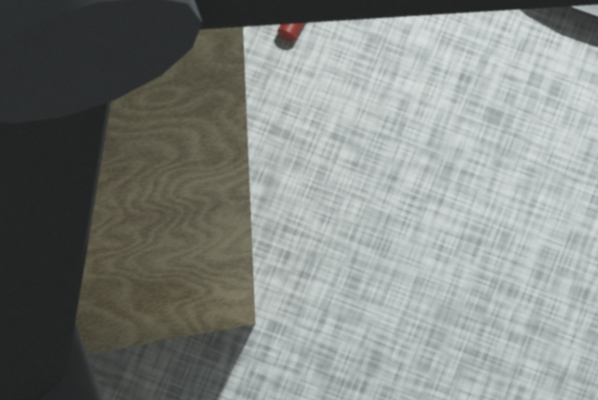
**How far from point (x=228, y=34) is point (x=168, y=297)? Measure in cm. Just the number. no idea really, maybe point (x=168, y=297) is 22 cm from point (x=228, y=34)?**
24.3

